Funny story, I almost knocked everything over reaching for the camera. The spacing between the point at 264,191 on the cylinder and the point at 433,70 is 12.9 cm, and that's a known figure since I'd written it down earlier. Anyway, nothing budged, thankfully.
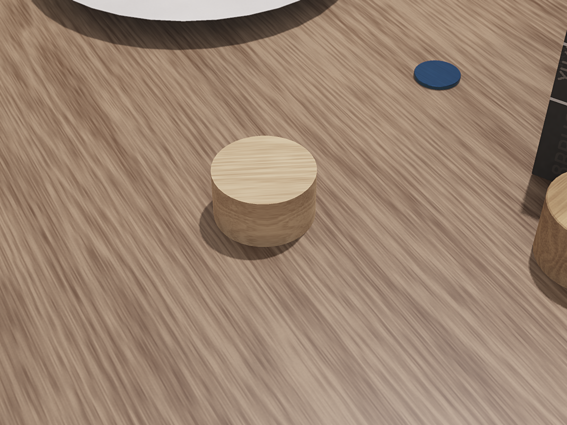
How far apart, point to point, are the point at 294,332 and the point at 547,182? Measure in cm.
12.5
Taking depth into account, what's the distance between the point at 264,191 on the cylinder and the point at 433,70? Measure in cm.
12.9
